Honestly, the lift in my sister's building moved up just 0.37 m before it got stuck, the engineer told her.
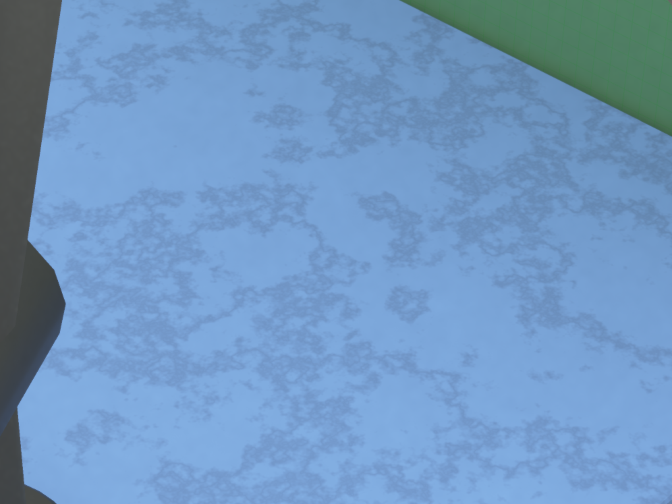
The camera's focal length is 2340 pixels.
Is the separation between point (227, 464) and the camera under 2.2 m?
yes
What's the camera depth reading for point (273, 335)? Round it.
1.6 m
